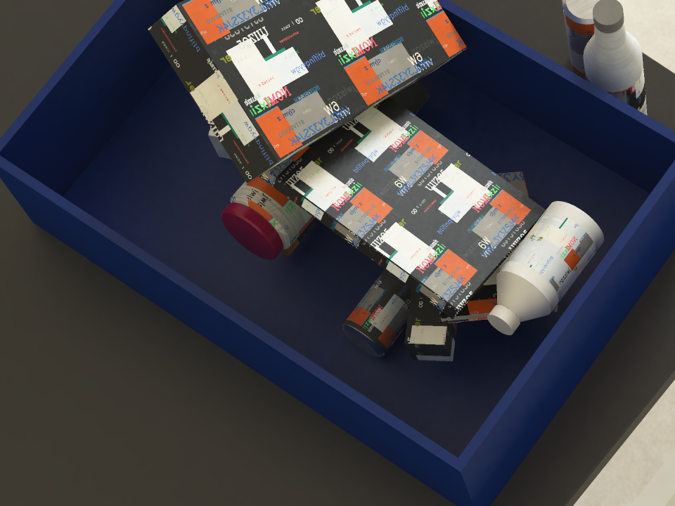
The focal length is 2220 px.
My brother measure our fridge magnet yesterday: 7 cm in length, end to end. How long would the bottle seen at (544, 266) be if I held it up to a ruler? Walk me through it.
Depth: about 216.6 cm
Opposite edges: (496, 329), (584, 212)
Apparent size = sqrt((584 - 496)^2 + (329 - 212)^2) = 146 px
Physical size = depth * apparent size / focal length = 216.6 * 146 / 2220 = 14.2 cm
